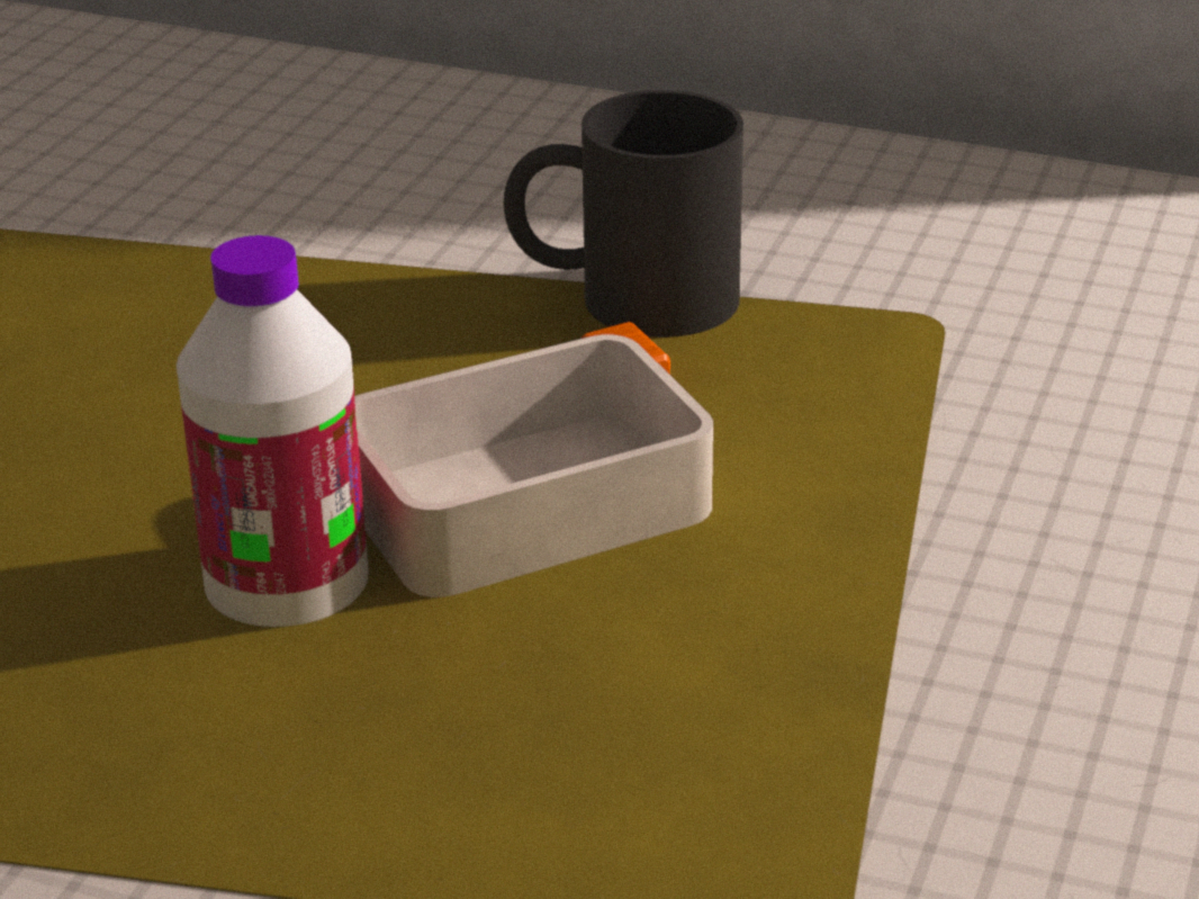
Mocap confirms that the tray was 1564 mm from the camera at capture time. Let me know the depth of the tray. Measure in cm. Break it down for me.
Depth ≈ 156.4 cm, as given
No estimate is needed, so the answer is 156.4 cm.
